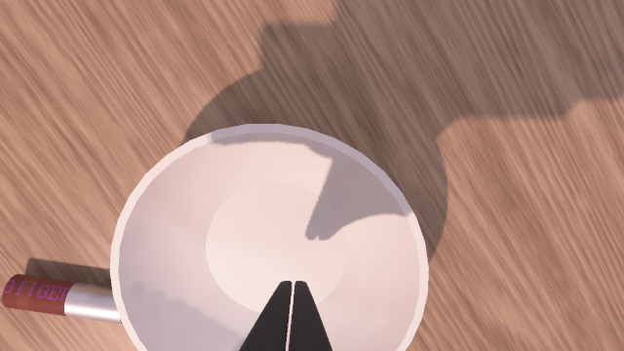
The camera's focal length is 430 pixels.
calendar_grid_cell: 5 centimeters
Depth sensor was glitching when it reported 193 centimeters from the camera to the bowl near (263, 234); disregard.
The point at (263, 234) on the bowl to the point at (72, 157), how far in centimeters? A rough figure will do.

9 centimeters

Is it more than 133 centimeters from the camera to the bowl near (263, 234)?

no

